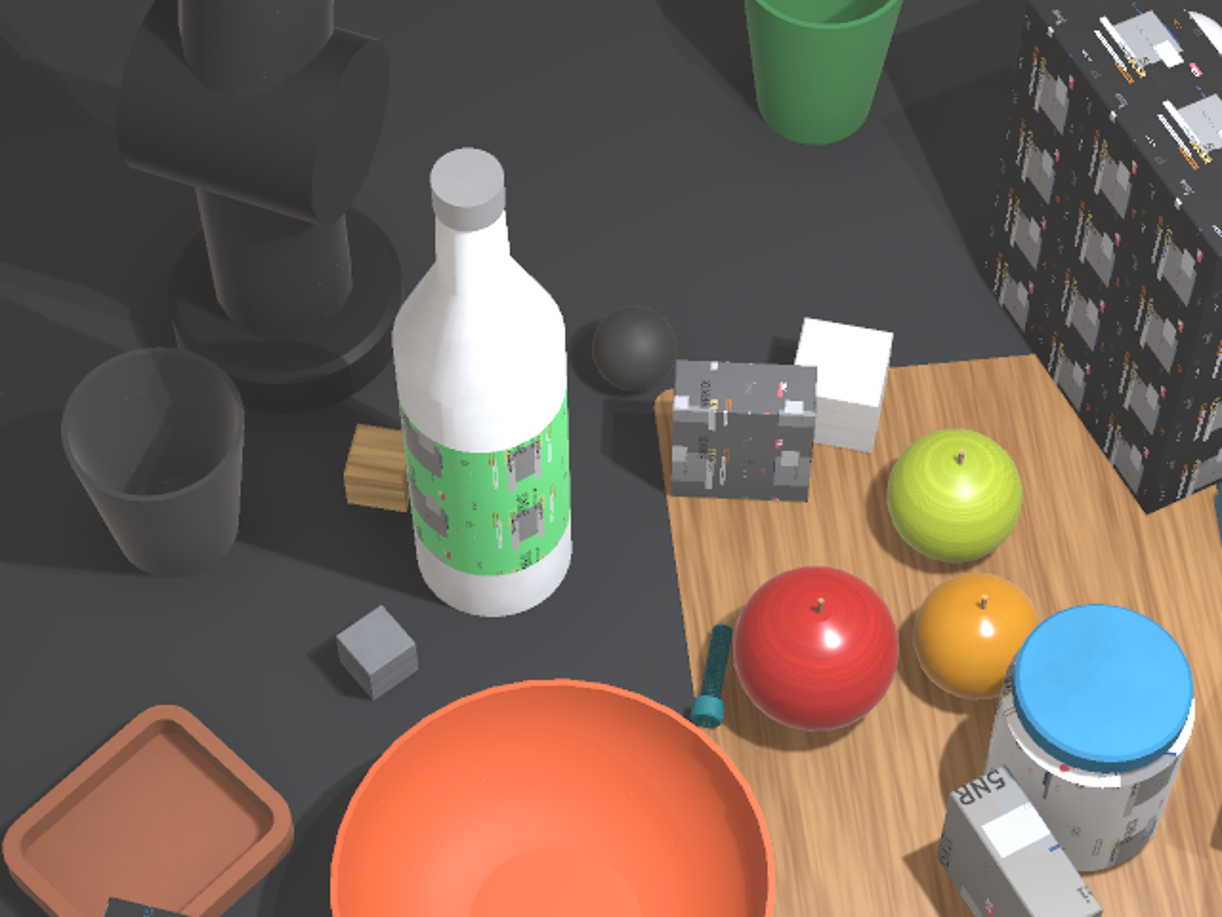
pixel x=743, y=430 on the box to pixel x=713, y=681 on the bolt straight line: 0.12 m.
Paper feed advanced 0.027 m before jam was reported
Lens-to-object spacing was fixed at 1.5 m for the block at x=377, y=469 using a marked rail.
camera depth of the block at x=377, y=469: 1.5 m.
